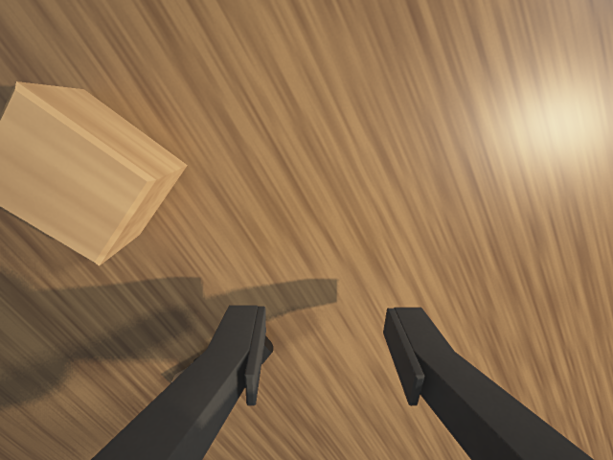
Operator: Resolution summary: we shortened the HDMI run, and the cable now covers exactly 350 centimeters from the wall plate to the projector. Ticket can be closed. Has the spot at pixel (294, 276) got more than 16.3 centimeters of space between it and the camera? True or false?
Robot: false
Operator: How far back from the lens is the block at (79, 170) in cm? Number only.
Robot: 7.8
